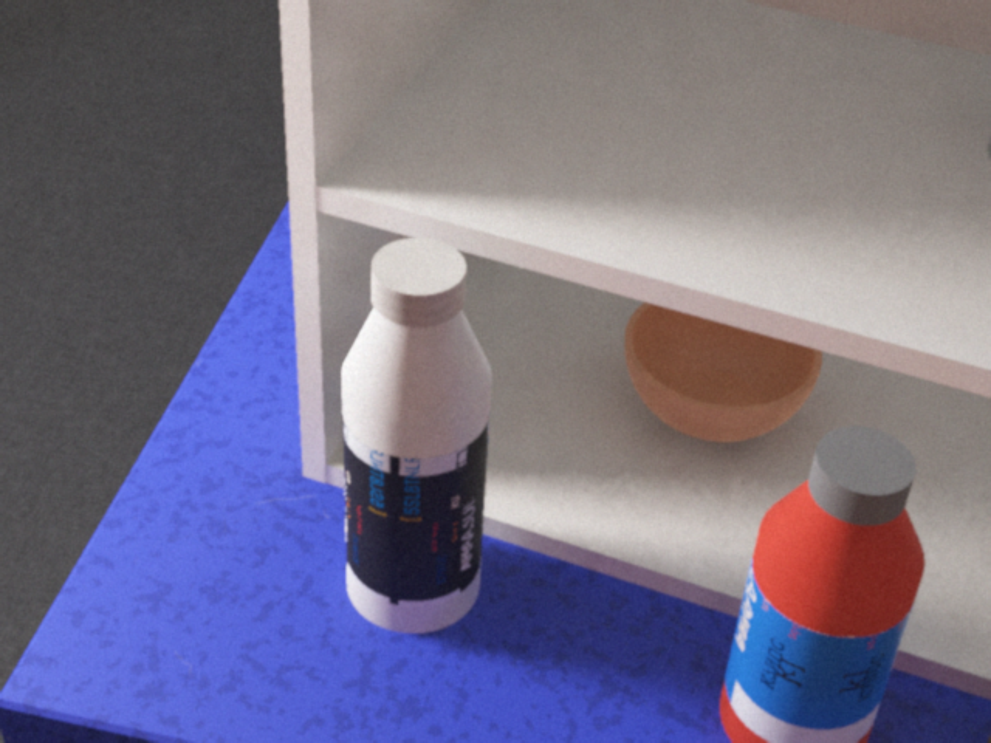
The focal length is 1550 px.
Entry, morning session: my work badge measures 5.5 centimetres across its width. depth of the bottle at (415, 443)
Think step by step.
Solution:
Actual span ≈ 4.9 cm
Endpoints: (344, 435), (488, 435)
Span in the image = 488 - 344 = 144 px
Depth = focal length × actual span / span in the image = 1550 × 4.9 / 144 = 52.7 cm
